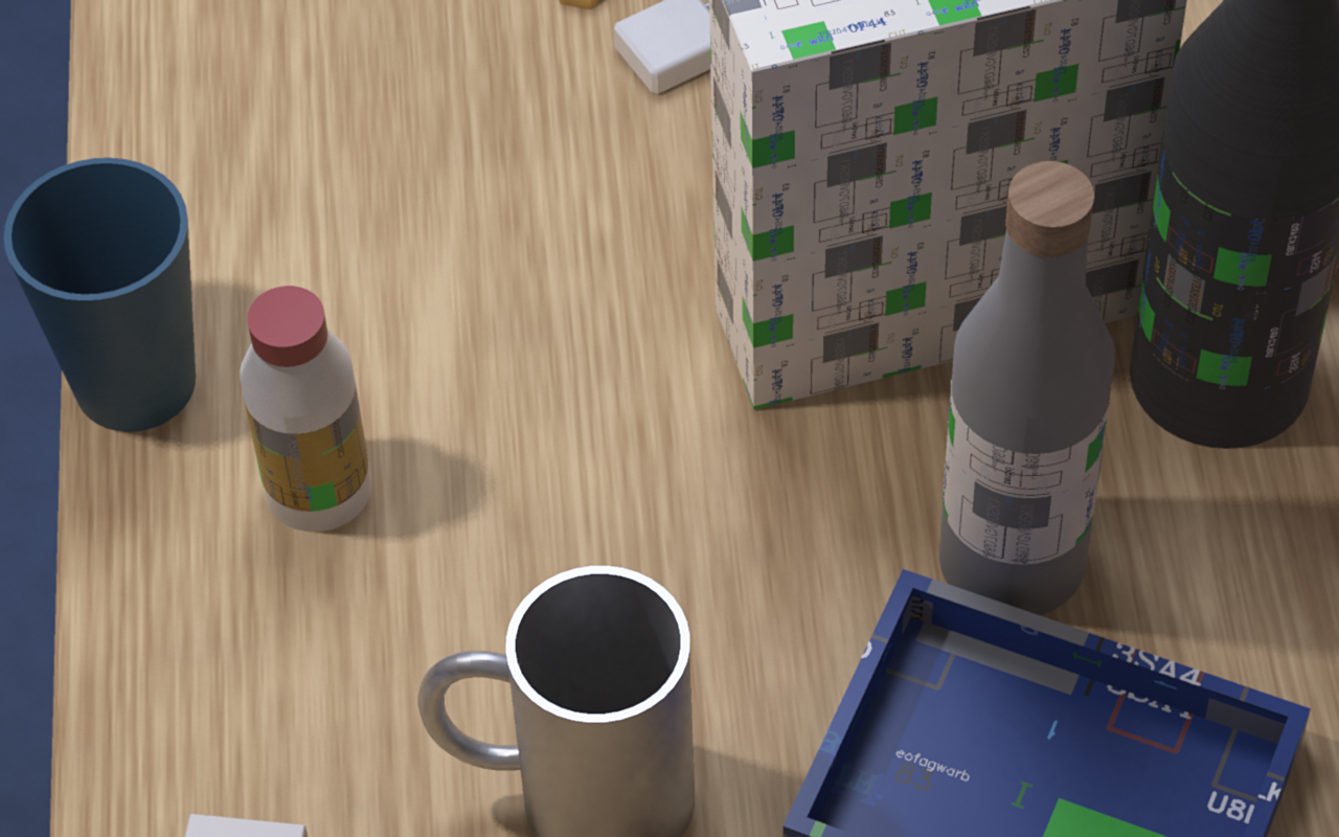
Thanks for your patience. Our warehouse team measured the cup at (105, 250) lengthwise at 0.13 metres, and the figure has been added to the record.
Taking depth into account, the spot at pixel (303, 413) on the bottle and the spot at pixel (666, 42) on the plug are 0.33 metres apart.
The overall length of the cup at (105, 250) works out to 0.13 metres.
